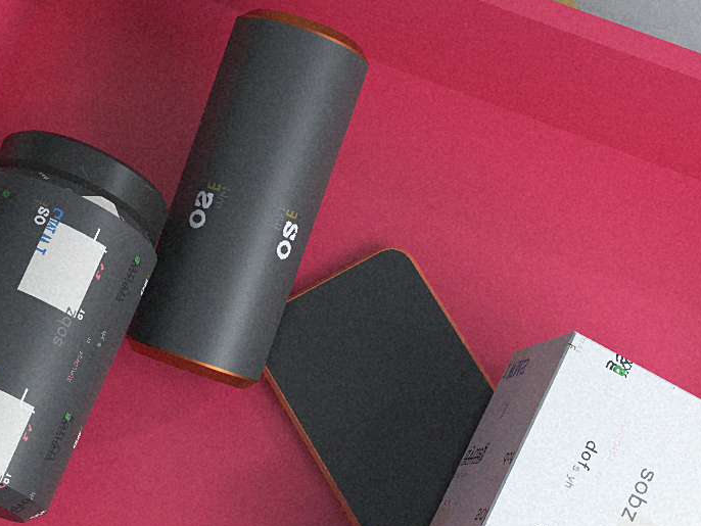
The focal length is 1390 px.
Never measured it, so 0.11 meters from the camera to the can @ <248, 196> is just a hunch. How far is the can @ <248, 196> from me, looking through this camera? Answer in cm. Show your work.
Real span ≈ 5.1 cm
Edge pixels: (183, 172), (315, 218)
Span in the image = √((315 − 183)² + (218 − 172)²) = 140 px
Distance from the camera = focal length × real span ÷ span in the image = 1390 × 5.1 ÷ 140 = 50.6 cm
